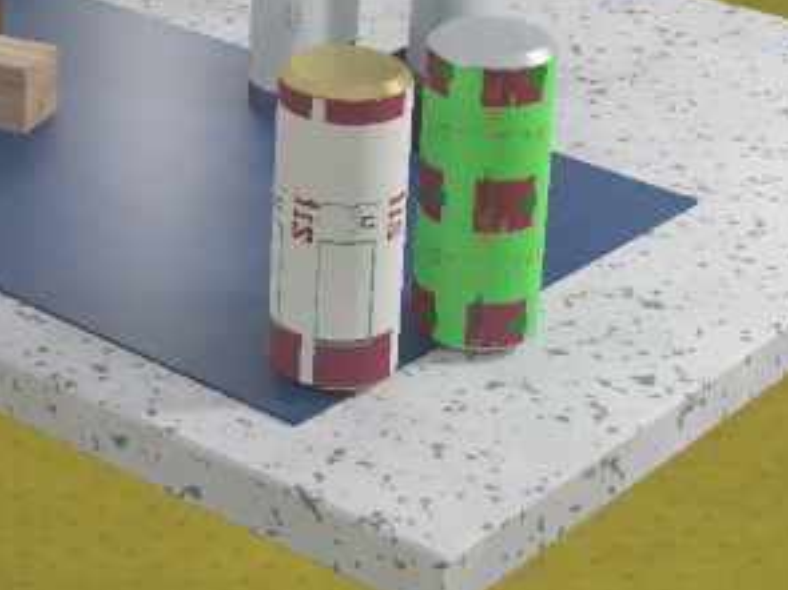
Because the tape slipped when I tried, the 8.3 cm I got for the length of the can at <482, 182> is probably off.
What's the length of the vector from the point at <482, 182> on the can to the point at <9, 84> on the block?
About 31.3 cm, straight-line.
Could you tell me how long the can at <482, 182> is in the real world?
My estimate is 14 cm.
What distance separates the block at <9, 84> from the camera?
Estimated at 128.5 cm.
